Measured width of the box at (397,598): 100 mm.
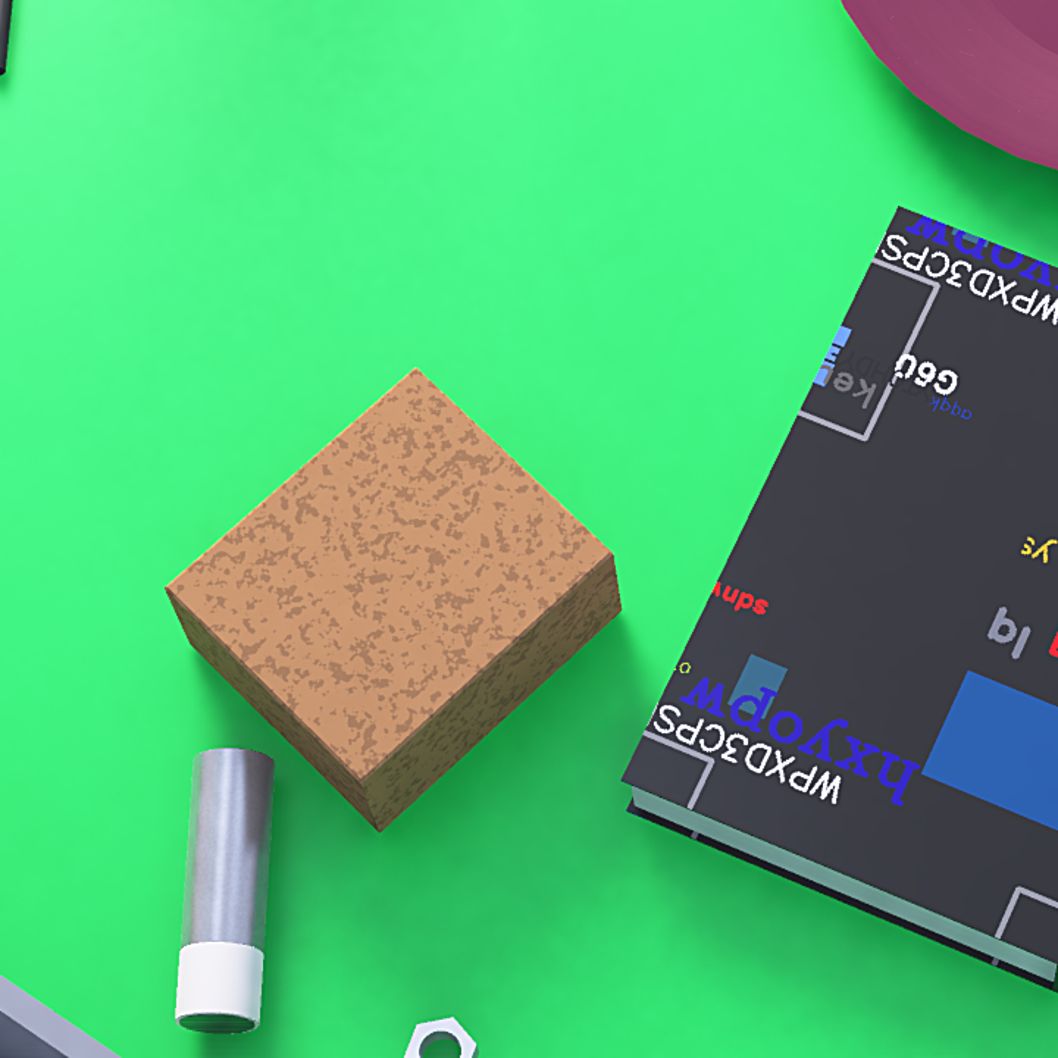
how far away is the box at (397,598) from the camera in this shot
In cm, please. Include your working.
Real size = 10.0 cm (as stated)
Endpoints: (264, 718), (528, 475)
Apparent size = √((528 − 264)² + (718 − 475)²) = 359 px
Focal length ≈ 3860 px
Distance = focal length × real size / apparent size = 3860 × 10.0 / 359 = 107.5 cm
